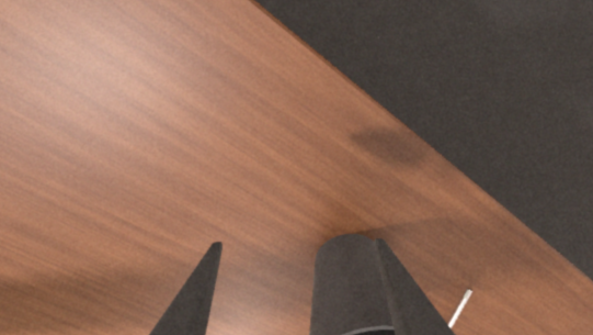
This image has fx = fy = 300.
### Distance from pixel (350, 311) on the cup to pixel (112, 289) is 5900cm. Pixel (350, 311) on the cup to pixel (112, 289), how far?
Roughly 22.8cm. The 5900cm figure must have the wrong number or unit.

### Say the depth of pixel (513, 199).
104.5cm

